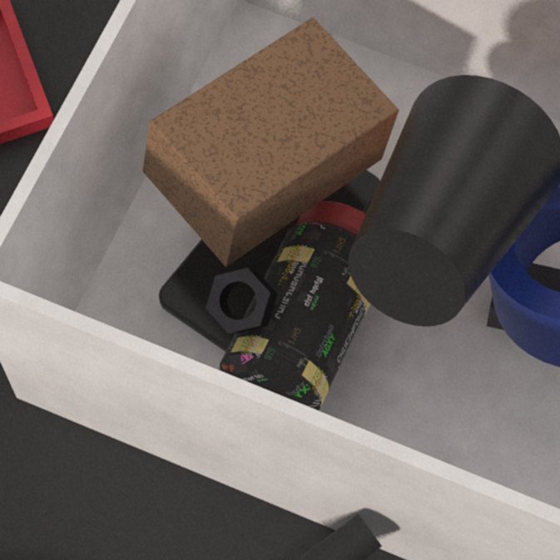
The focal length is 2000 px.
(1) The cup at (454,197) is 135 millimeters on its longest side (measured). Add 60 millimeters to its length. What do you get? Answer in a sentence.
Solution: That would be 195 millimeters.
